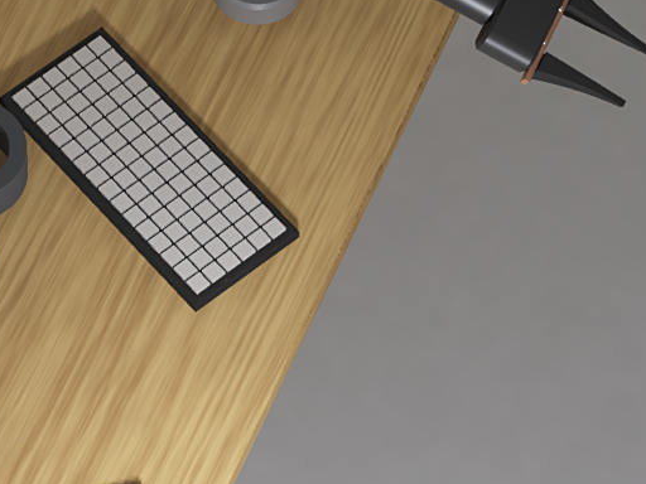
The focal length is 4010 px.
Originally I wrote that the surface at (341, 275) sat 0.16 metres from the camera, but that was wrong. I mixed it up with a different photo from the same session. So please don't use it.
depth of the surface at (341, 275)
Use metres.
4.63 metres

